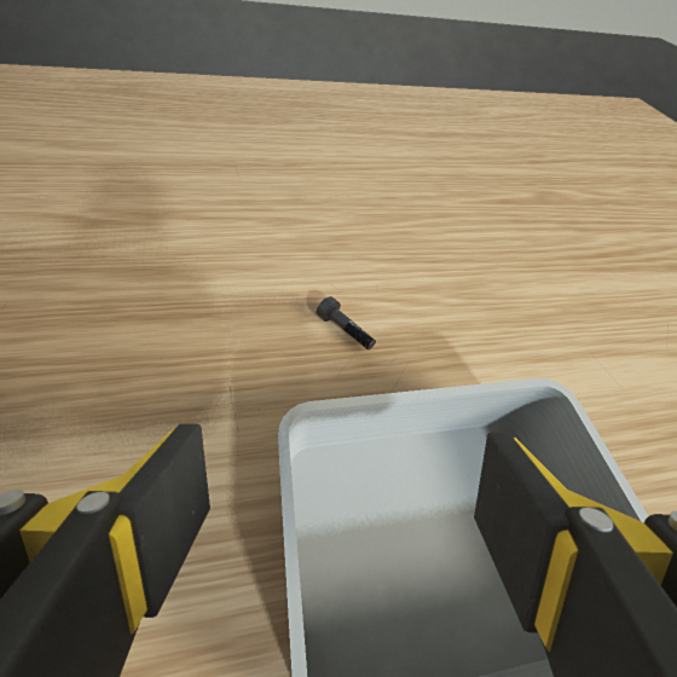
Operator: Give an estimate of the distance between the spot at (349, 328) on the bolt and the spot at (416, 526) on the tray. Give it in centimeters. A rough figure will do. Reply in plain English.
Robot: The spot at (349, 328) on the bolt and the spot at (416, 526) on the tray are 11 cm apart.
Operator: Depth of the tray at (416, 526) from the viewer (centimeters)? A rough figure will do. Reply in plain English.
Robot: The camera sees the tray at (416, 526) at a depth of 16 cm.
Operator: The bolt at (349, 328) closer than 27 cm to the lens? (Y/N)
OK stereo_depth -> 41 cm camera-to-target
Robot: N
